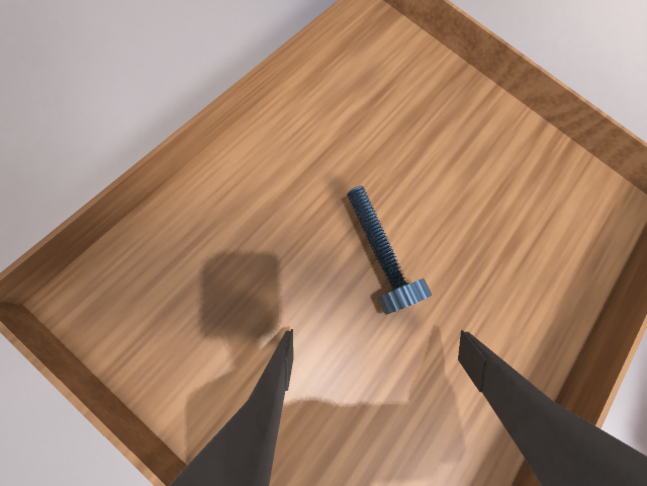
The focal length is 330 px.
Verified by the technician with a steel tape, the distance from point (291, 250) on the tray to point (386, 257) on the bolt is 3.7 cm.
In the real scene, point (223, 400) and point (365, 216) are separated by 8.2 cm, point to point.
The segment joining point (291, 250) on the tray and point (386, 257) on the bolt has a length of 3.7 cm.
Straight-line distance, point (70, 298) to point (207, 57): 11.8 cm.
